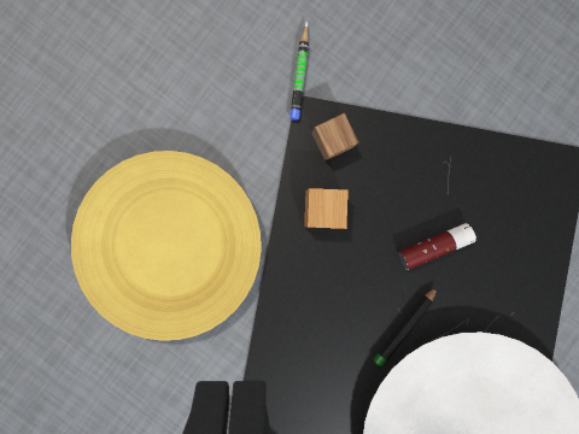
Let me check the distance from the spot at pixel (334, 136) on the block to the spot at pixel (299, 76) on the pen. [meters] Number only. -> 0.067
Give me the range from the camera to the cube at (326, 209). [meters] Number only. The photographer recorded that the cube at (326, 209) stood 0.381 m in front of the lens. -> 0.381
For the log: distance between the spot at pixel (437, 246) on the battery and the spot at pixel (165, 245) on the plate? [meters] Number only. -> 0.237
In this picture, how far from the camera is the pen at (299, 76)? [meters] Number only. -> 0.405
